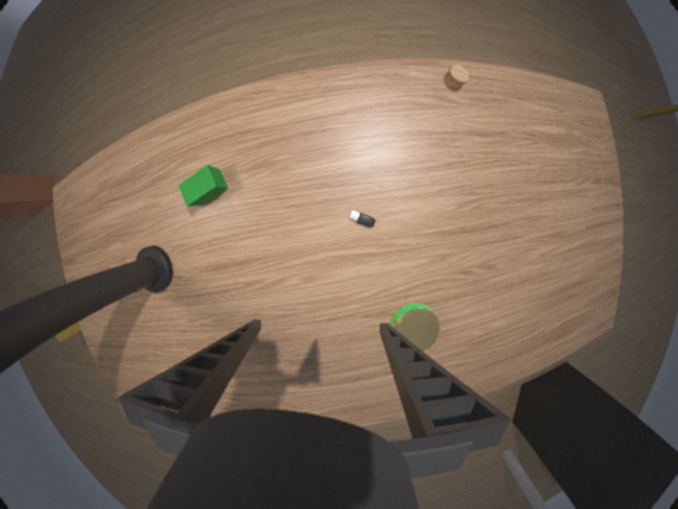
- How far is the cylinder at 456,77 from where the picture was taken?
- 33.4 centimetres
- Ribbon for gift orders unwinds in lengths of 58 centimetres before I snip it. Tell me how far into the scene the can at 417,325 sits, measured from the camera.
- 40 centimetres
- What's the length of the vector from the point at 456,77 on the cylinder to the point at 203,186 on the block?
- 44.9 centimetres
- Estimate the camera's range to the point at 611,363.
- 121.5 centimetres
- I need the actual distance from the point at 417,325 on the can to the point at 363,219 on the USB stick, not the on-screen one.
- 19.3 centimetres
